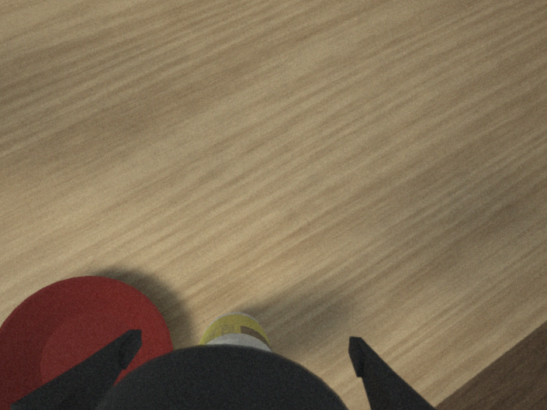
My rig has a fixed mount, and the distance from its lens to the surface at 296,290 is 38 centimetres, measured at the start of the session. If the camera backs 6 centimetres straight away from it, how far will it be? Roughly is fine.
44 centimetres.
